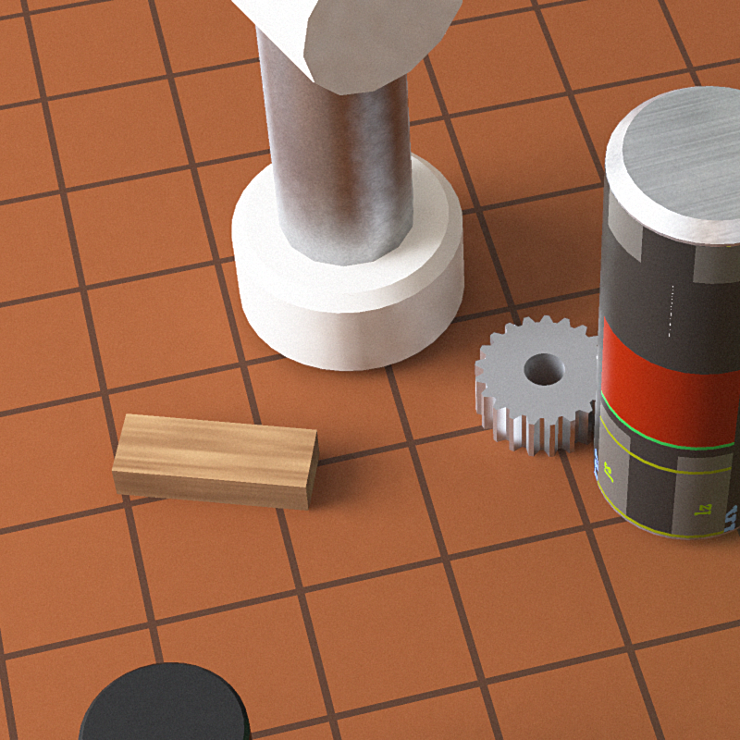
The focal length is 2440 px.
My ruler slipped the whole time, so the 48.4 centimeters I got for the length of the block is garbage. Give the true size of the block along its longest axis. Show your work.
Distance ≈ 69.1 cm
Opposite edges: (117, 453), (315, 470)
Size in pixels = √((315 − 117)² + (470 − 453)²) = 199 px
True size = distance × size in pixels / focal length = 69.1 × 199 / 2440 = 5.6 cm
